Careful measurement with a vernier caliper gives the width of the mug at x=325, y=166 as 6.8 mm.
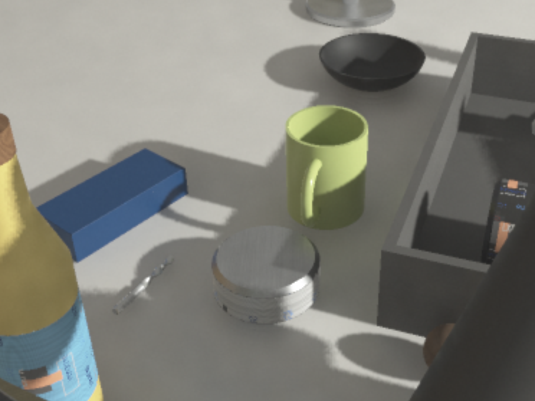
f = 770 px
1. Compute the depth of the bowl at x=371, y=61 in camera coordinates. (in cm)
95.7 cm.
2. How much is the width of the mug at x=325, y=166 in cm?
Roughly 6.8 cm. The 6.8 mm figure must have the wrong number or unit.
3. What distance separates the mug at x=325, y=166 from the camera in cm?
64.9 cm.
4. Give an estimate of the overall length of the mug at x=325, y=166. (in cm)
11.2 cm.
